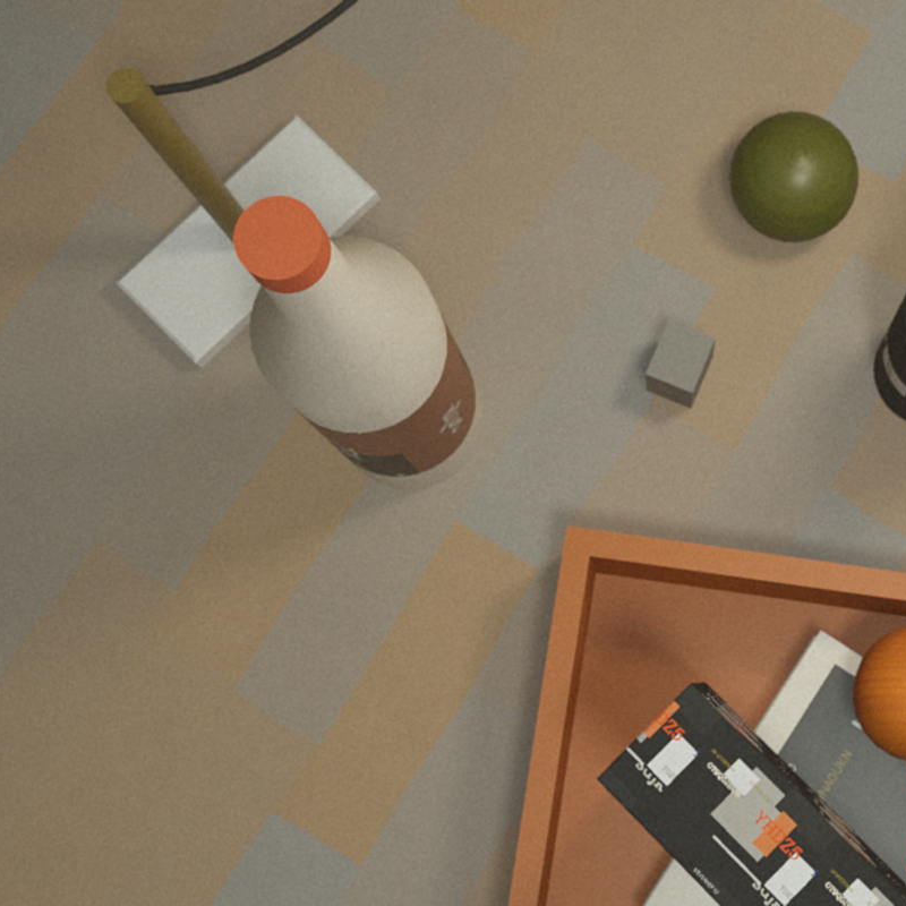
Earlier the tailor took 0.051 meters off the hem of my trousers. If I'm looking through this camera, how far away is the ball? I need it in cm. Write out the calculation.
True size ≈ 6.4 cm
Opposite edges: (729, 176), (857, 176)
Size in the image = 857 - 729 = 128 px
Focal length ≈ 1650 px
Distance = focal length * true size / size in the image = 1650 * 6.4 / 128 = 82.5 cm
